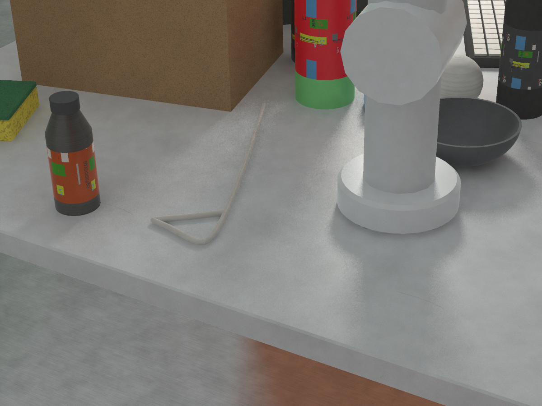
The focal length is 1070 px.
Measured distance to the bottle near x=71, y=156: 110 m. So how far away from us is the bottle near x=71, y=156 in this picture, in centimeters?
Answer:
I think there's been a mix-up: it looks like 109.7 cm, not 110 m.
